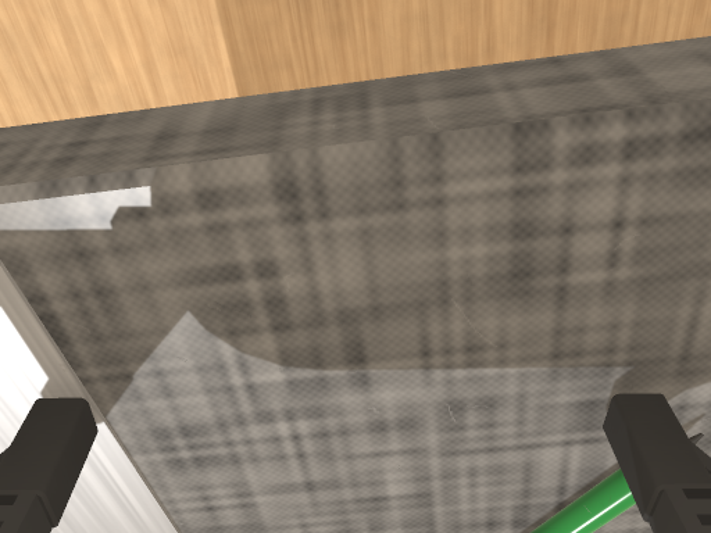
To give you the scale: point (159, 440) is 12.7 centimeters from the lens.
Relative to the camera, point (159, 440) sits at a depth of 12.7 centimeters.
